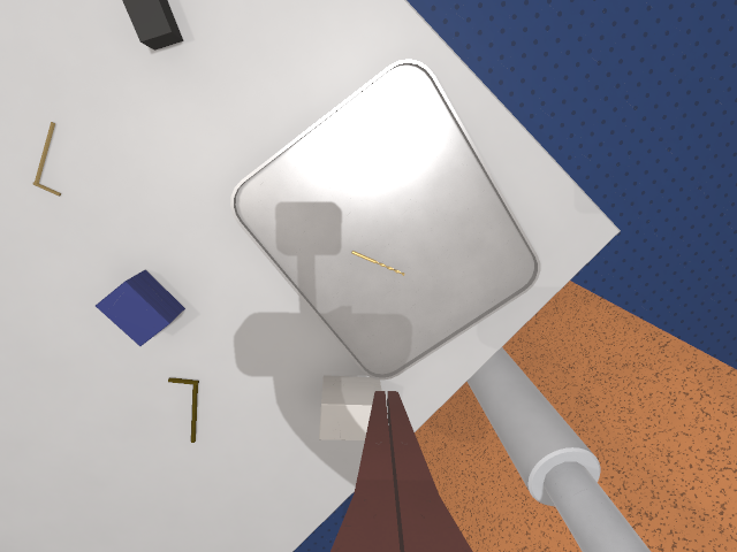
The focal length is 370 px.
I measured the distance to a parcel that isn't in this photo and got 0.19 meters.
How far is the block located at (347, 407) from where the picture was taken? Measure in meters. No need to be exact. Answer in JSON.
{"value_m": 0.36}
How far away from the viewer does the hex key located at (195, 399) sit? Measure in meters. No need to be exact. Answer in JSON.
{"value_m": 0.39}
